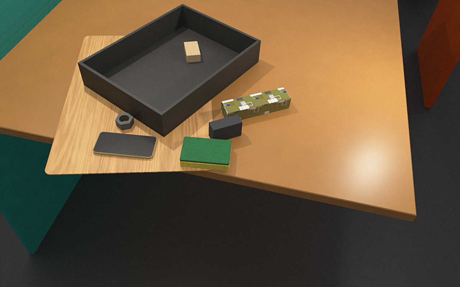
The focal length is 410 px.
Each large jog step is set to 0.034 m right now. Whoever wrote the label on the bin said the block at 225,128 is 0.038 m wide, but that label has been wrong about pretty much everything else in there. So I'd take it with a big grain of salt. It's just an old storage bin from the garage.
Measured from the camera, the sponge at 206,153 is 0.929 m away.
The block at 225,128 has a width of 0.053 m.
